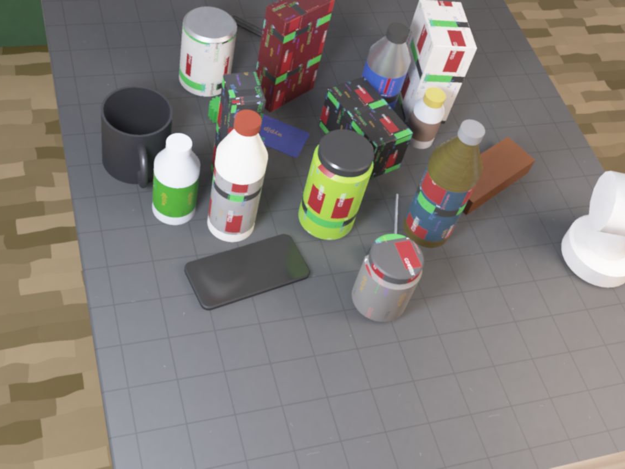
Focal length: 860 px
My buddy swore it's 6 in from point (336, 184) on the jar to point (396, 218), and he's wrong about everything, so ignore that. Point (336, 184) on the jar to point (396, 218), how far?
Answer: 6.5 in.
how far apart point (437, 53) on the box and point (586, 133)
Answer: 52.8 in.
